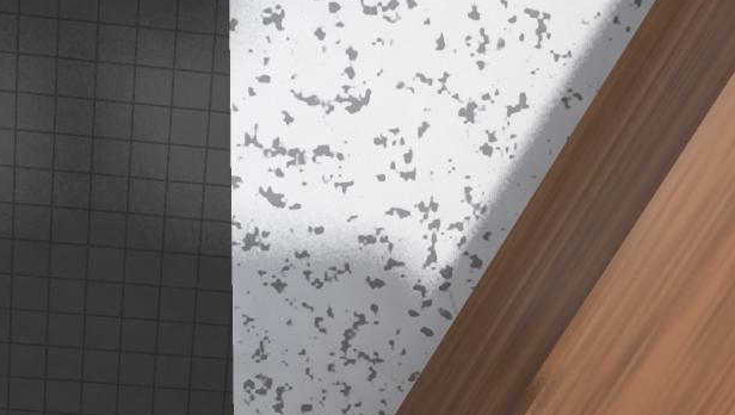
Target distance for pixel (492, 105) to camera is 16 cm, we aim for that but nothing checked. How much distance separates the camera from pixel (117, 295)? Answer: Pixel (117, 295) sits 21.6 cm from the camera.
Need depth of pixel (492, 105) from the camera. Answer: The camera sees pixel (492, 105) at a depth of 21 cm.
